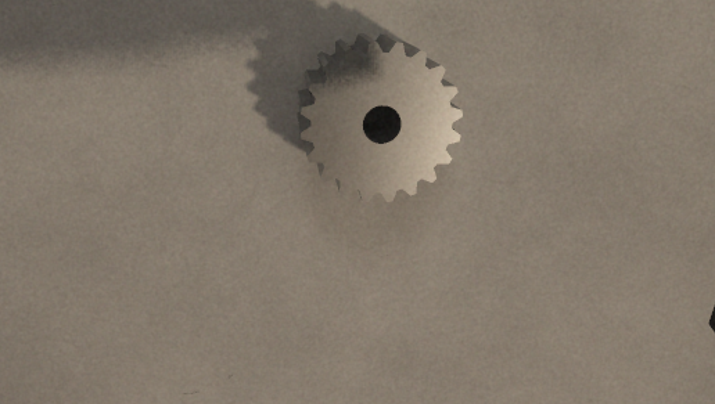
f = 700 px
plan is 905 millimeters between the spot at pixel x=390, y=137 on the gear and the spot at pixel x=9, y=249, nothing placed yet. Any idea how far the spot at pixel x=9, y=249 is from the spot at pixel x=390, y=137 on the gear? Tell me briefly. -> About 101 millimeters, straight-line.
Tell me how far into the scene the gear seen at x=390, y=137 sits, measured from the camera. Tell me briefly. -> 155 millimeters from the camera.
